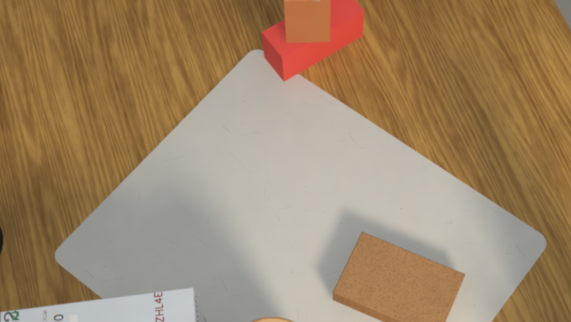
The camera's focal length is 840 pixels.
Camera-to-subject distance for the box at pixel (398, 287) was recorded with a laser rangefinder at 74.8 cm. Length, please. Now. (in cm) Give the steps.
Depth = 74.8 cm (as stated)
Endpoints: (346, 265), (450, 309)
Apparent size = √((450 − 346)² + (309 − 265)²) = 113 px
Actual size = depth × apparent size ÷ focal length = 74.8 × 113 ÷ 840 = 10.1 cm
